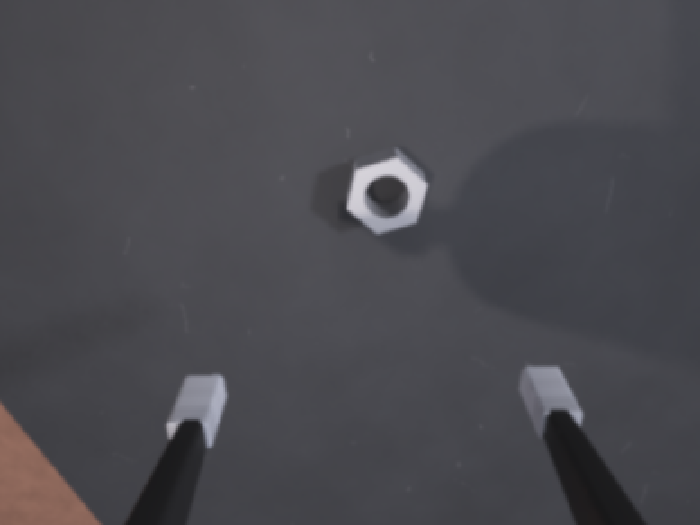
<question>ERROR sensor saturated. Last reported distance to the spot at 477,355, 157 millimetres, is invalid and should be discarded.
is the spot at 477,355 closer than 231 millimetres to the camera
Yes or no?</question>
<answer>no</answer>
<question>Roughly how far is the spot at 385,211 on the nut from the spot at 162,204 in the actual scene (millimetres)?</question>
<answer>105 millimetres</answer>
